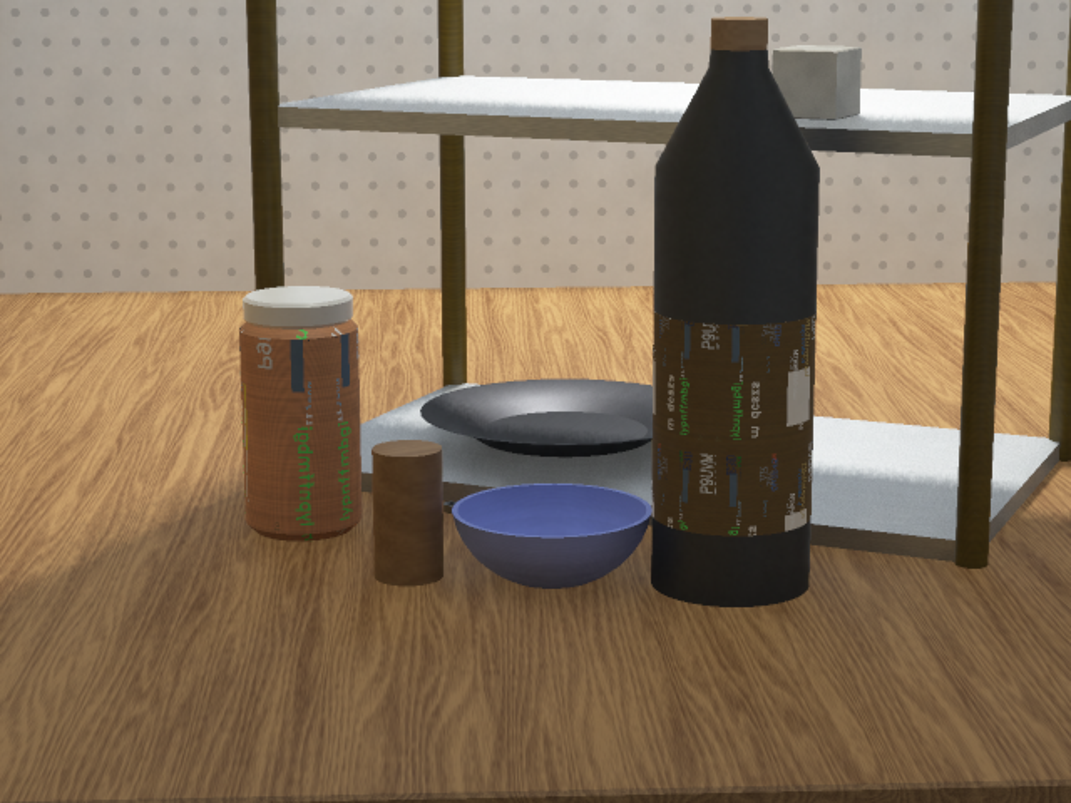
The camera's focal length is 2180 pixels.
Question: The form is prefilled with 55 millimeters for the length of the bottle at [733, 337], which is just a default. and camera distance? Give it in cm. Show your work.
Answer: Physical span ~ 31.3 cm
Edge pixels: (732, 606), (739, 17)
Span in the image = sqrt((739 - 732)**2 + (606 - 17)**2) = 589 px
Depth = focal length * physical span / span in the image = 2180 * 31.3 / 589 = 115.8 cm
